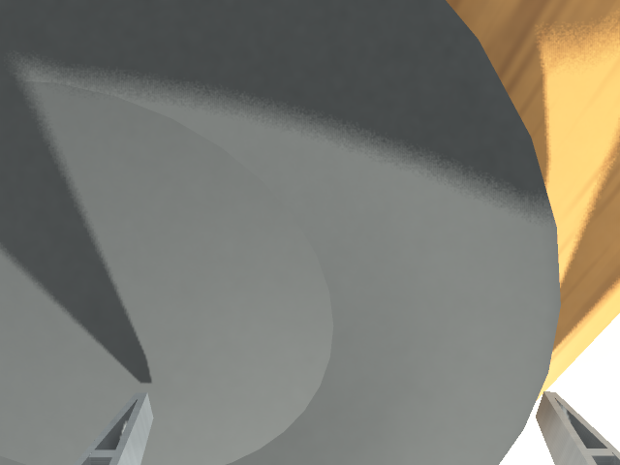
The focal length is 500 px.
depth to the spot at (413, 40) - 7.7 cm
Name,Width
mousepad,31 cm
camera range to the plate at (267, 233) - 11.3 cm
